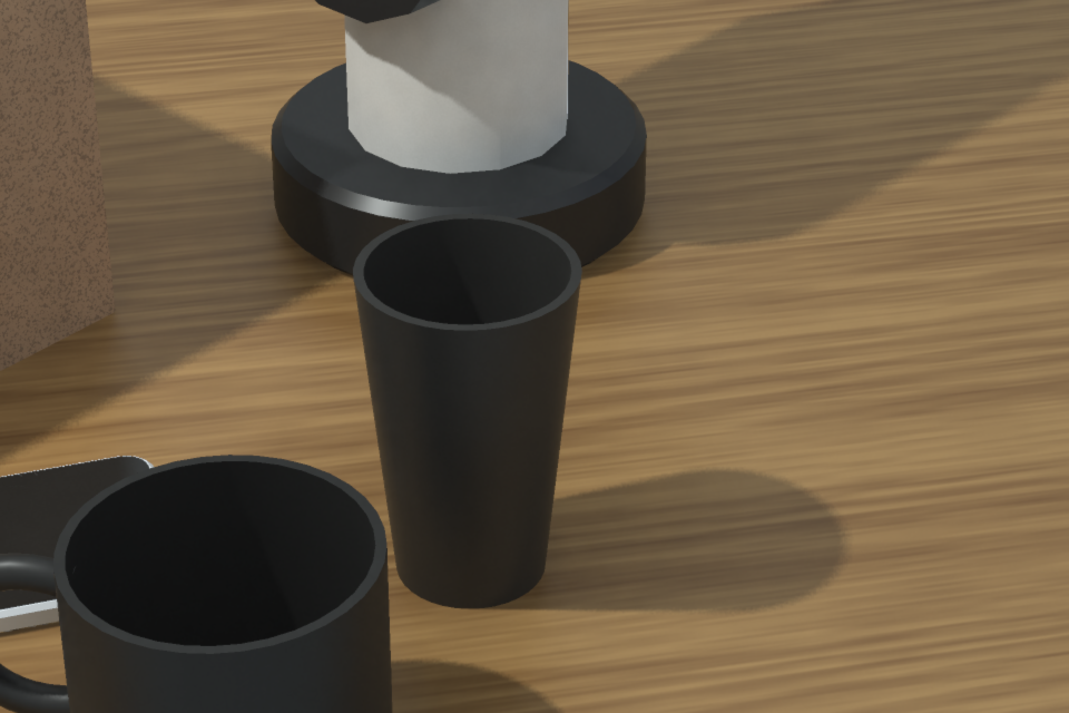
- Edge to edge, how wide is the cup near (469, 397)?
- roughly 56 millimeters
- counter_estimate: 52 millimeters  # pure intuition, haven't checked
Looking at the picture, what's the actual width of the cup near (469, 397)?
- roughly 56 millimeters
